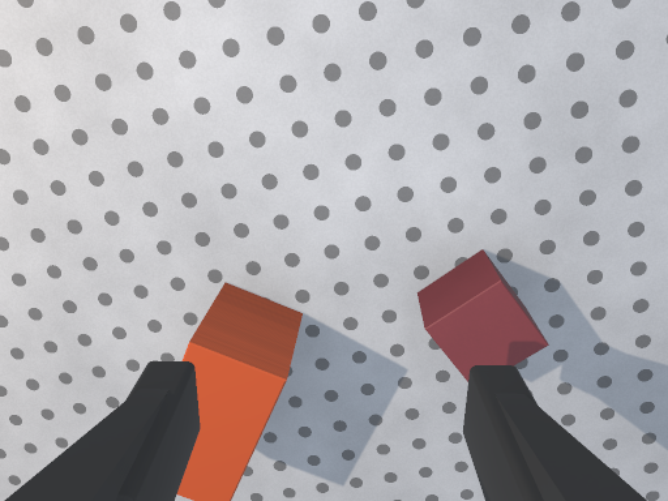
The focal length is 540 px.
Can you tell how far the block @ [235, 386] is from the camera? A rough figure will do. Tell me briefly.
Maybe 18 cm.
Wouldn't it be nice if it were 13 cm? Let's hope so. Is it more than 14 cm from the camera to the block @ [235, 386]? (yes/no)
Yes
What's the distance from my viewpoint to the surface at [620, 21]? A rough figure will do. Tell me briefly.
Roughly 18 cm.
